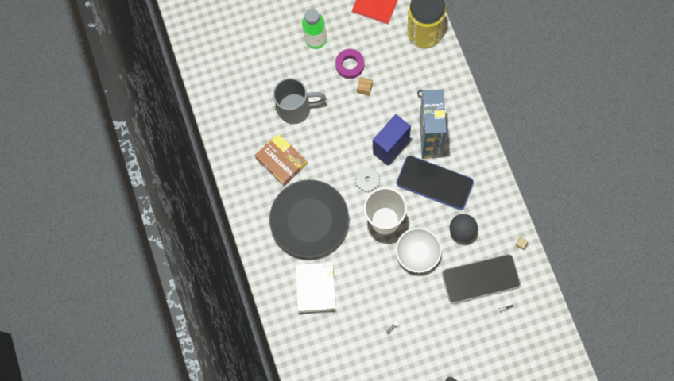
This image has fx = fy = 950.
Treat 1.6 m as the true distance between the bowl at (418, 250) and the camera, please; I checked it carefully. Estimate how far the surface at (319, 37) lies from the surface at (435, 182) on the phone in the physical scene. I get 0.33 m.
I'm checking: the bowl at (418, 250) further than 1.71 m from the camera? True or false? False.
